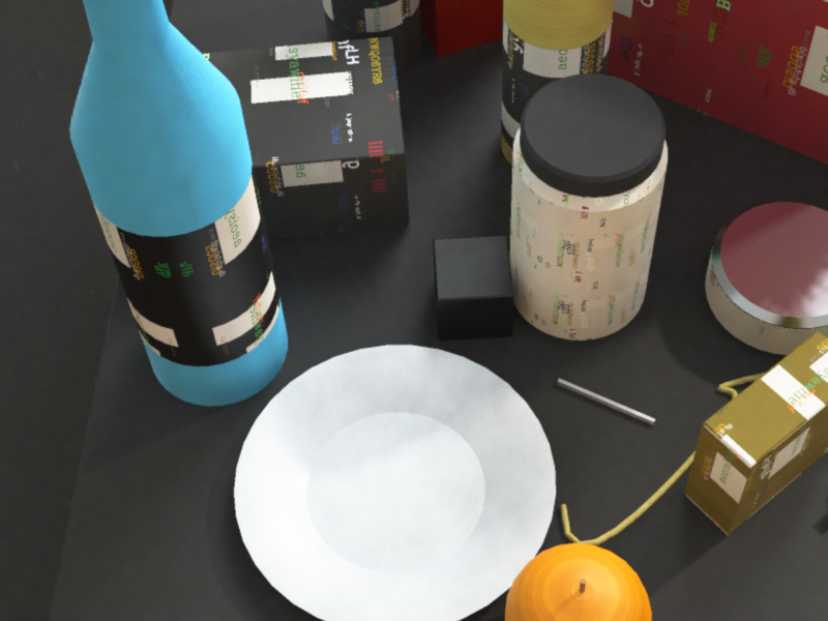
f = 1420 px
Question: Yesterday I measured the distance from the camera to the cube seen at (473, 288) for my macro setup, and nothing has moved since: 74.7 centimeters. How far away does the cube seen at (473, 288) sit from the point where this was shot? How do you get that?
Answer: Distance from the camera ≈ 74.7 cm (given)
There's nothing to calculate: the depth is 74.7 cm.
